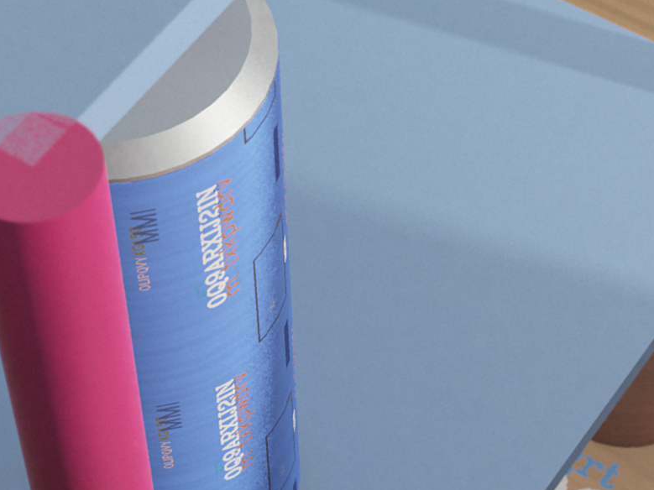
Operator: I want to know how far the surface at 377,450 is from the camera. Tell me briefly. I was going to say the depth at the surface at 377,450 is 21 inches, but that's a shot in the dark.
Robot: 18.7 inches.
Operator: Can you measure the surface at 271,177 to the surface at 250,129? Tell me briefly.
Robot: Just about 0.7 inches.
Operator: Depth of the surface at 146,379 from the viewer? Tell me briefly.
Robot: 15.5 inches or so.
